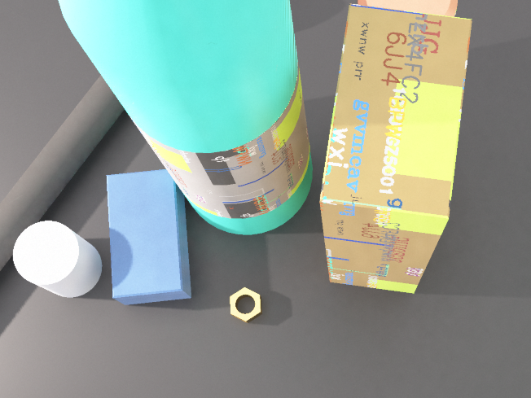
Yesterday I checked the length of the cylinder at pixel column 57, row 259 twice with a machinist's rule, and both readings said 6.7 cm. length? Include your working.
Physical size = 6.7 cm (given)
No estimate is needed, so the answer is 6.7 cm.
